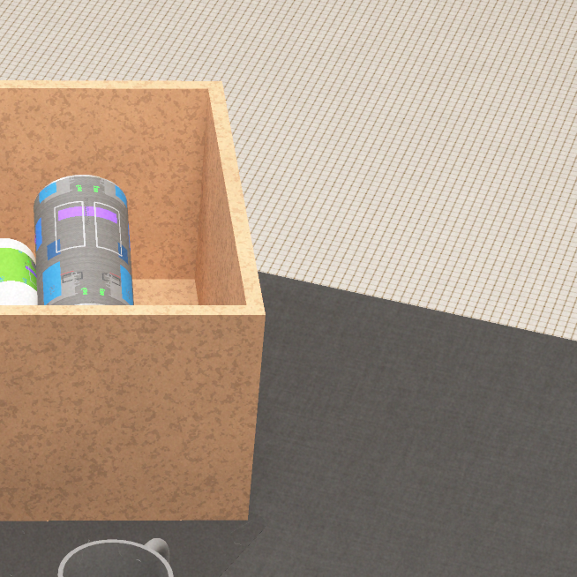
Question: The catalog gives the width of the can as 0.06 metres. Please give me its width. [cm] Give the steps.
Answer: Actual size ≈ 6.0 cm (given)
No estimate is needed, so the answer is 6.0 cm.
